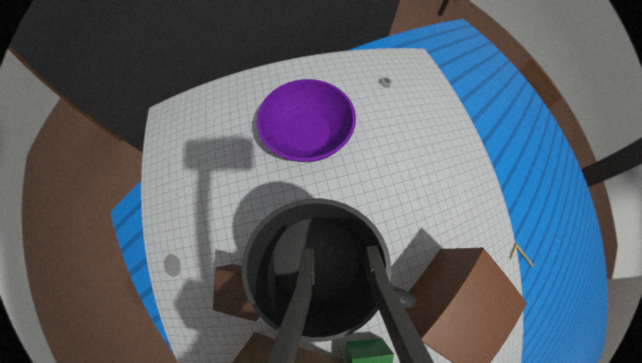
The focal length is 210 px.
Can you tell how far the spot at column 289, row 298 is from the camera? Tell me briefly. Approximately 156 millimetres.
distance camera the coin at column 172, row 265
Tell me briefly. About 173 millimetres from the camera.
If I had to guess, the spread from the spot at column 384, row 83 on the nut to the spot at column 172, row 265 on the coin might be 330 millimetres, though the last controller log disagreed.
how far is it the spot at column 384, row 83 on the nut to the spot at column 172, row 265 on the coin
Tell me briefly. Straight line: 323 millimetres.
